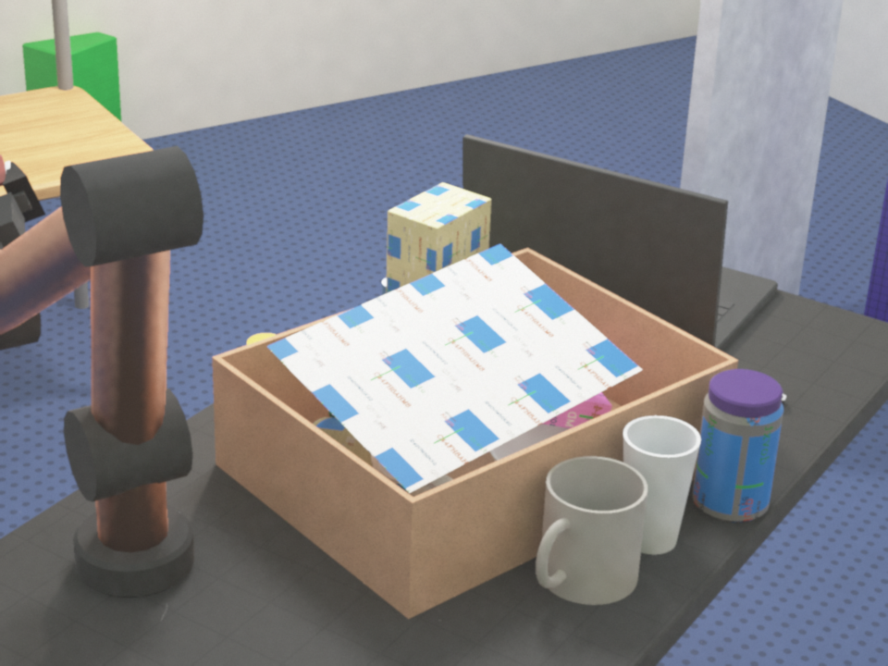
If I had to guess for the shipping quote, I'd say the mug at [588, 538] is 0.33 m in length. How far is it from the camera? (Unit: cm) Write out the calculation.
Real size: about 13.0 cm
Endpoints: (583, 603), (599, 457)
Size in pixels = sqrt((599 - 583)^2 + (603 - 457)^2) = 147 px
Focal length: about 1720 px
Depth = focal length * real size / size in pixels = 1720 * 13.0 / 147 = 152.1 cm
